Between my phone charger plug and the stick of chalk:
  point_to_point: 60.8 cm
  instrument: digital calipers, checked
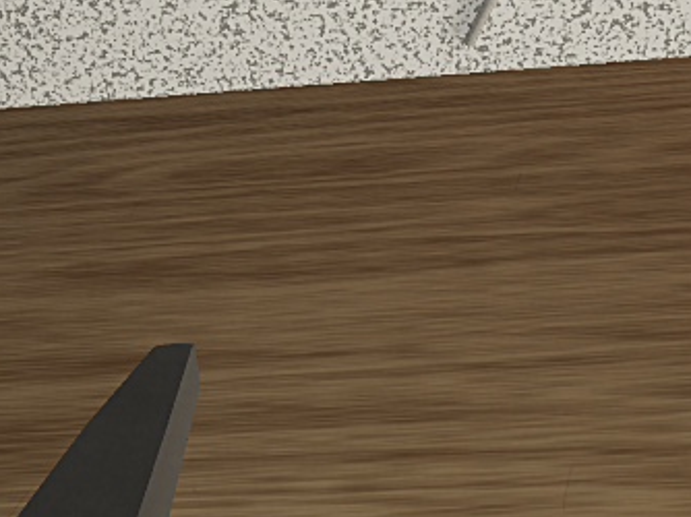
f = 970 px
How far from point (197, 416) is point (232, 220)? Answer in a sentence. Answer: The direct distance between point (232, 220) and point (197, 416) works out to 24 cm.
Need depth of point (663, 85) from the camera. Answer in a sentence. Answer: Measured from the camera, point (663, 85) is 97.6 cm away.
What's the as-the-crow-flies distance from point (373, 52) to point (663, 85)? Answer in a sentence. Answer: The distance from point (373, 52) to point (663, 85) is 76 cm.
